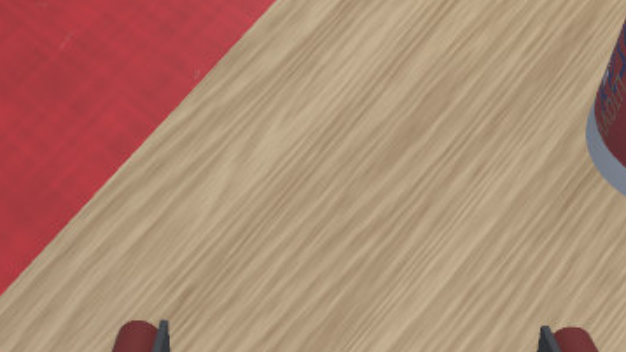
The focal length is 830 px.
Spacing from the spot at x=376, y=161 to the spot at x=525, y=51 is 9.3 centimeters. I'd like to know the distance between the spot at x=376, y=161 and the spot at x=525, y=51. It comes to 9.3 centimeters.
